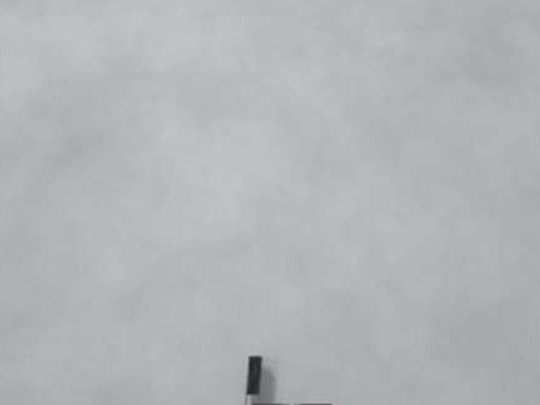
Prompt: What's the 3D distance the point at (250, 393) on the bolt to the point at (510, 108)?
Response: 0.164 meters

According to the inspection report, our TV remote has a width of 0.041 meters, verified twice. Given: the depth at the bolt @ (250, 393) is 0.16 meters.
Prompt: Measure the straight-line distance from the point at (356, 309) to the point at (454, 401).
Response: 0.043 meters

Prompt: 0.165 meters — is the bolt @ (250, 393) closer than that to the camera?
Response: Yes

